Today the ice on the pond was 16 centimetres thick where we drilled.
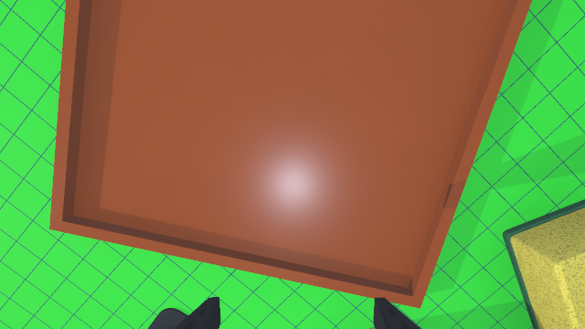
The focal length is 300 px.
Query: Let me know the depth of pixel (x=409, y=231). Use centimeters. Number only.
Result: 18.3
